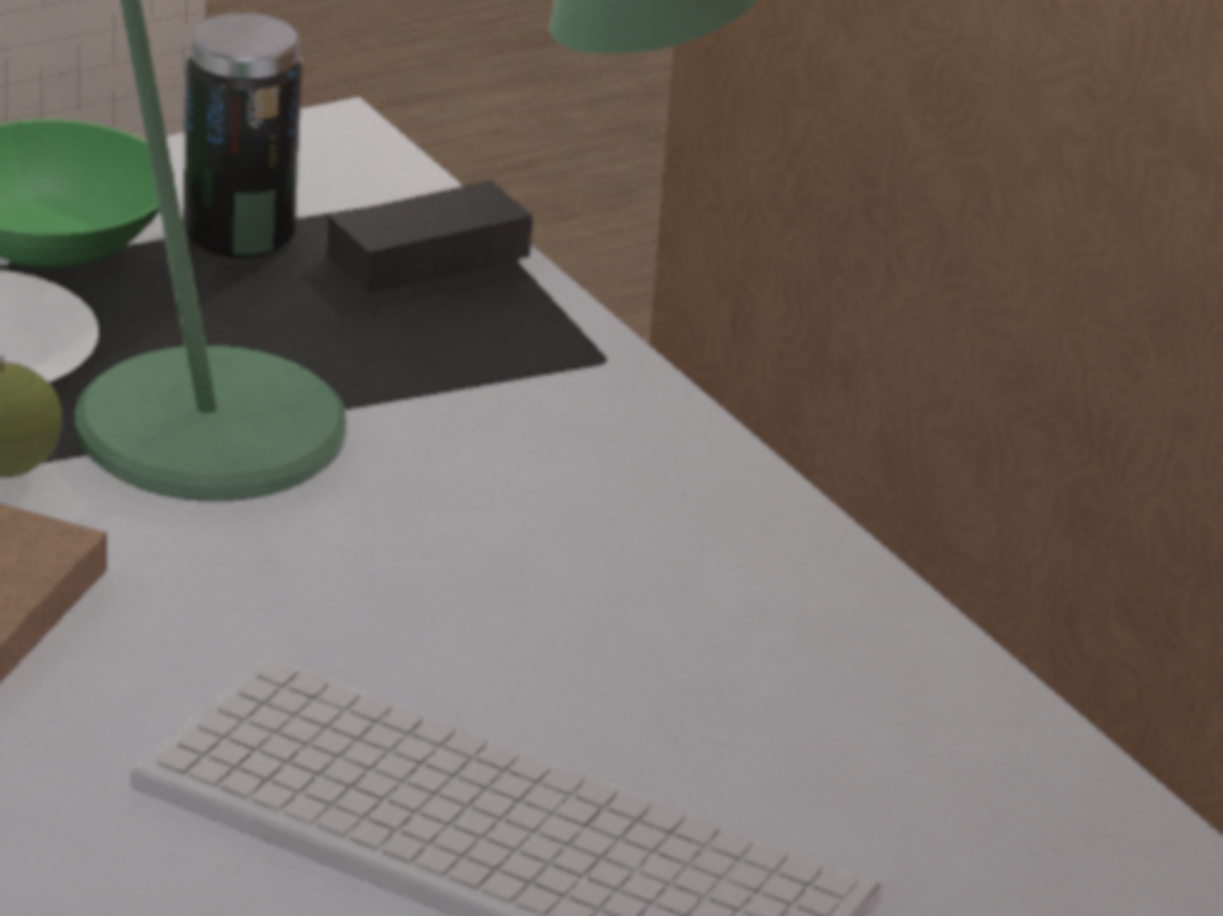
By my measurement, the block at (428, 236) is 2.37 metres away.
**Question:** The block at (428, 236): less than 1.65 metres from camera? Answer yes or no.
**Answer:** no

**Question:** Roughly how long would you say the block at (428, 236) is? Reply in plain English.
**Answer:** 0.11 metres end to end.

